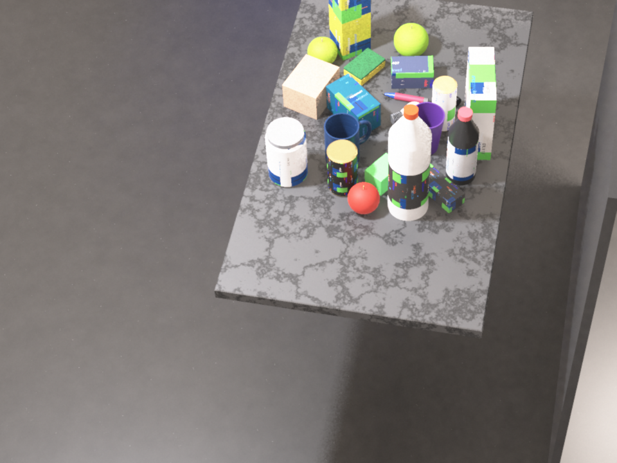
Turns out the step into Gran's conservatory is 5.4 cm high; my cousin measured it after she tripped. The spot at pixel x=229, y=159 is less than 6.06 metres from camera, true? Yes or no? yes
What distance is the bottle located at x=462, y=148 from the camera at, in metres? 3 metres
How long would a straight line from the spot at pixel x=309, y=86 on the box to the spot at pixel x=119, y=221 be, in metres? 0.93 metres
